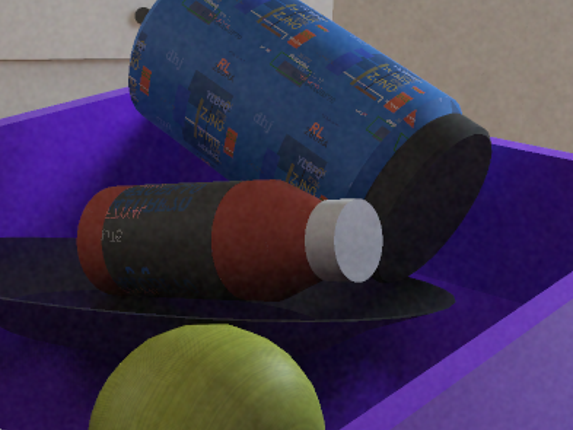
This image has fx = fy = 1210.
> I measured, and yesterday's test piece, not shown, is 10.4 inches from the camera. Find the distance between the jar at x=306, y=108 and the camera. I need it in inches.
19
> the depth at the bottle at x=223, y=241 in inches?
17.6
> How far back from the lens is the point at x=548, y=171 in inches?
21
